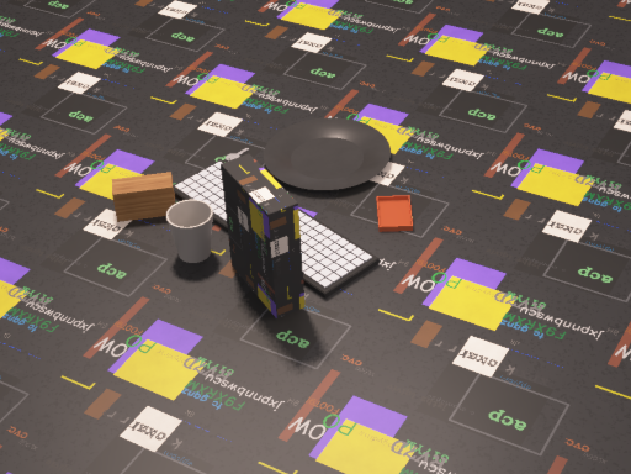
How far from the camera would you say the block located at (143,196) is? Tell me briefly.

Maybe 219 centimeters.

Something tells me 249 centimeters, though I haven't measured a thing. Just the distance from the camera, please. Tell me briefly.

Around 219 centimeters.

